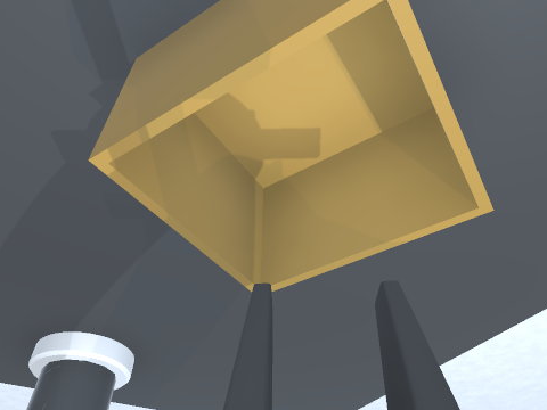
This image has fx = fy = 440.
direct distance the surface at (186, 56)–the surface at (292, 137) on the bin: 8.5 cm
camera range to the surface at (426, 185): 19.4 cm
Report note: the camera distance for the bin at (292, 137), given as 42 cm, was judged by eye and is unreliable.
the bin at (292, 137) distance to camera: 23.7 cm
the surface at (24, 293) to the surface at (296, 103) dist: 27.5 cm
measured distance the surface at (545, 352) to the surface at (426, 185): 211.3 cm
